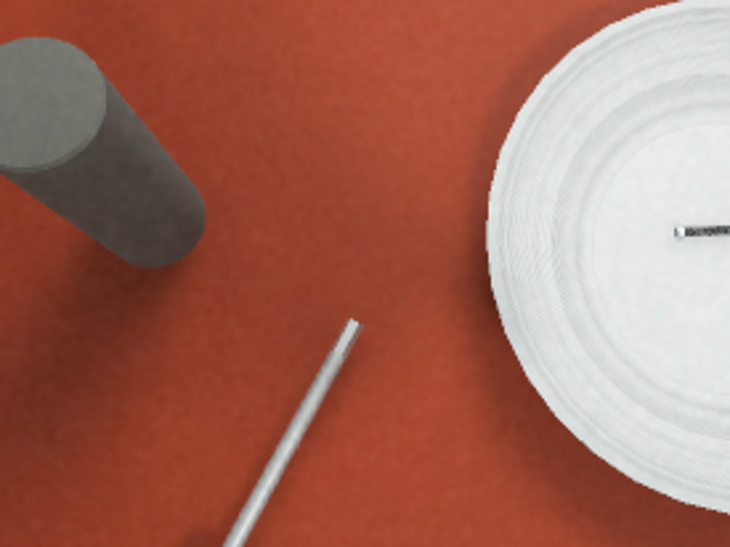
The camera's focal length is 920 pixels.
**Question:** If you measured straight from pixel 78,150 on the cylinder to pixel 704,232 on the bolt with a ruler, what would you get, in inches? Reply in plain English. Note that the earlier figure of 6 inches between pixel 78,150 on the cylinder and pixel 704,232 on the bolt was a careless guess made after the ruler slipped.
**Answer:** They're about 6.8 inches apart.

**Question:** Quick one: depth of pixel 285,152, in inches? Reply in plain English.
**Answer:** Estimated at 11.3 inches.

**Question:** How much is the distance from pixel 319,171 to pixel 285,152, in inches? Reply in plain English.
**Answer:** Just about 0.5 inches.

